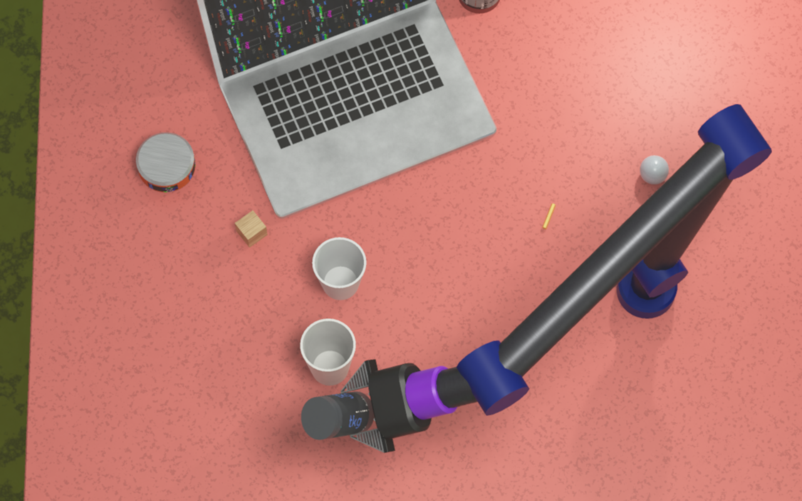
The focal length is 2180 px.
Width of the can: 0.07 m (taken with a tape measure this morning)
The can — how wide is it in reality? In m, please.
0.07 m
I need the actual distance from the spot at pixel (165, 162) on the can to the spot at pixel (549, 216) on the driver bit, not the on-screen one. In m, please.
Roughly 0.48 m
